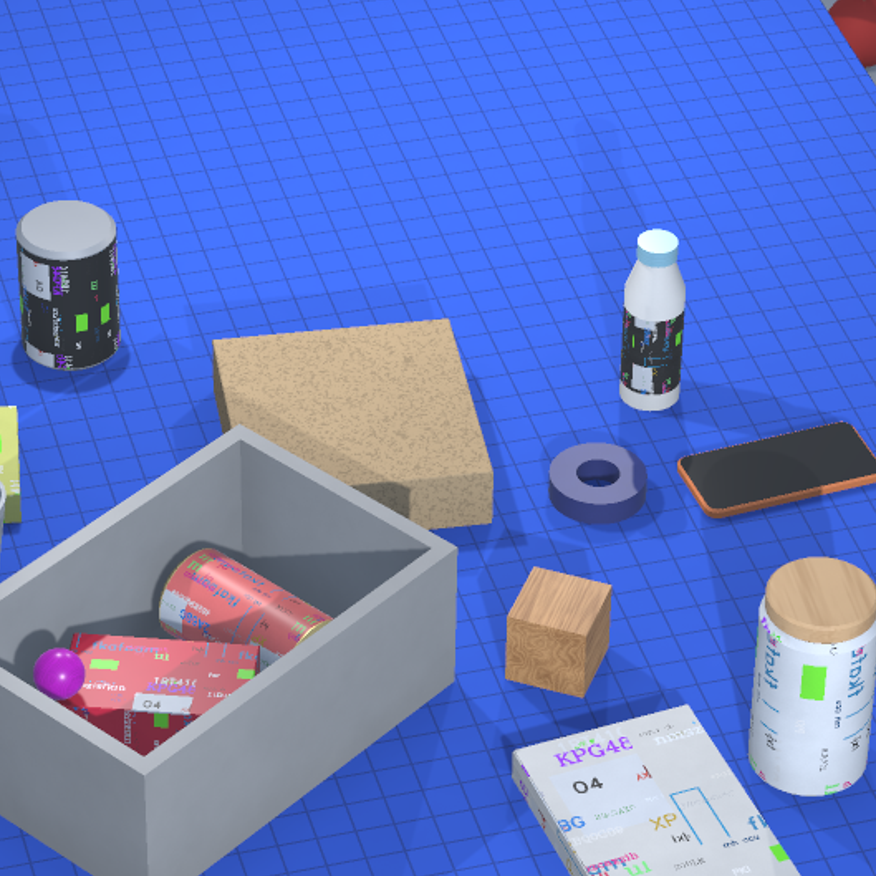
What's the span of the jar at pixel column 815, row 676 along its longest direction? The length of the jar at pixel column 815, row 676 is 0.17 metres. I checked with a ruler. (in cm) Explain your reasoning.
Physical span = 17.0 cm (as stated)
No estimate is needed, so the answer is 17.0 cm.
